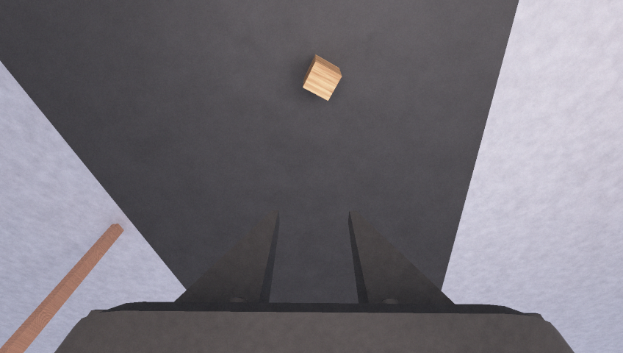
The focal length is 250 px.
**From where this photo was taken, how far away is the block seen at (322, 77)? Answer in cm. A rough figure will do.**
About 34 cm.

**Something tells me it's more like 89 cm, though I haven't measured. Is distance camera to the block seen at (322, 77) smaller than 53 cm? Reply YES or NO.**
YES

